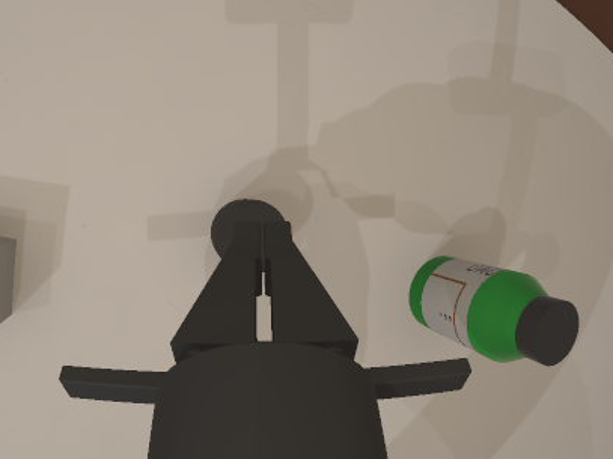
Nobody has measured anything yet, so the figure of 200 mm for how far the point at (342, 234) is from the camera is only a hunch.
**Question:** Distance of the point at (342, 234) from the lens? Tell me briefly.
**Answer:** Estimated at 255 mm.

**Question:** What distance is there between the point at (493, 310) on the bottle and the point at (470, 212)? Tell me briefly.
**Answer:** I'd say 94 mm.

